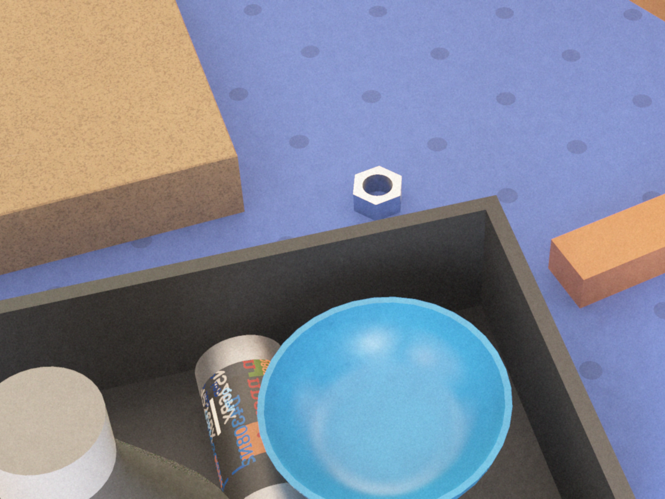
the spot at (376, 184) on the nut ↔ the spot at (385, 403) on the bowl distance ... 17.8 cm
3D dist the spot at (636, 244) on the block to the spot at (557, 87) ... 15.1 cm
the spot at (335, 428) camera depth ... 65.2 cm
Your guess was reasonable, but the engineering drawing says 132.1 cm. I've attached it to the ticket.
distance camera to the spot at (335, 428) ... 132.1 cm
